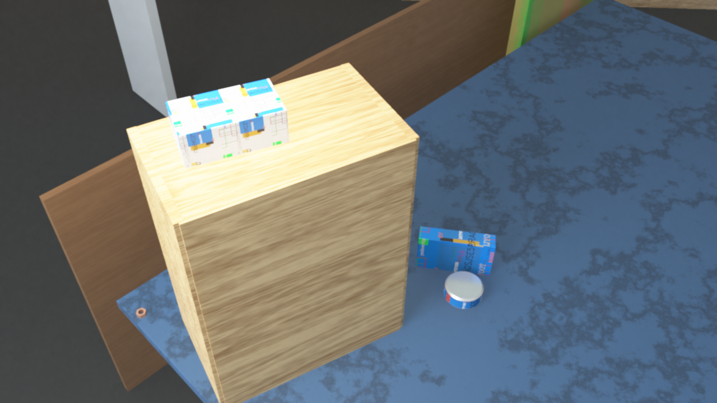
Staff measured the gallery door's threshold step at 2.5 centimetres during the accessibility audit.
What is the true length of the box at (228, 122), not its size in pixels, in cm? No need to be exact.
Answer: 17 centimetres
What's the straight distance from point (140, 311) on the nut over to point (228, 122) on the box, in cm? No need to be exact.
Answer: 65 centimetres
